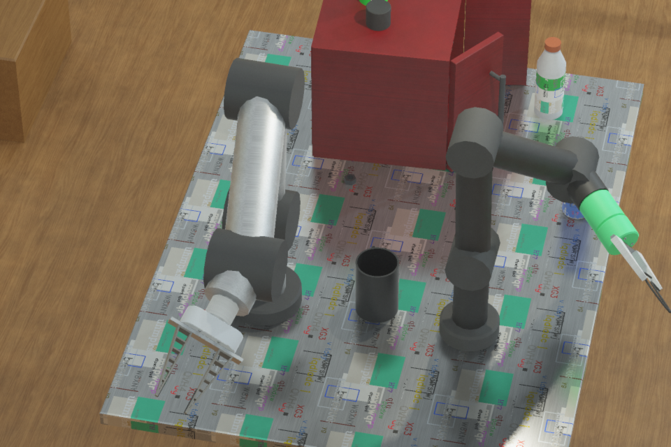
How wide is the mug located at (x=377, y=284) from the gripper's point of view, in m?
0.07

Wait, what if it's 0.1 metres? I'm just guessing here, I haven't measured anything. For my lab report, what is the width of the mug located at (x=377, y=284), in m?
0.07

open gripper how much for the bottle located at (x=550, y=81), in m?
0.05

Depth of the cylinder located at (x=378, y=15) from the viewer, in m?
4.66

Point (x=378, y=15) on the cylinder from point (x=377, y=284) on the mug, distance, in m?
0.52

